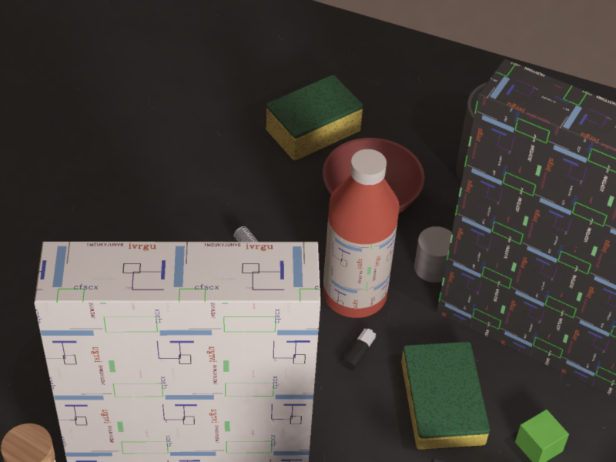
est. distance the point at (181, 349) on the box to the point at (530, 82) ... 13.8 in
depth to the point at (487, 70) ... 57 in
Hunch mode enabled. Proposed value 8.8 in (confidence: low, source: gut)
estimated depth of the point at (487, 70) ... 57 in
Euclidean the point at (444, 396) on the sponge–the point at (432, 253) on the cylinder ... 5.9 in
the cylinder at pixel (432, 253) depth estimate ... 48 in
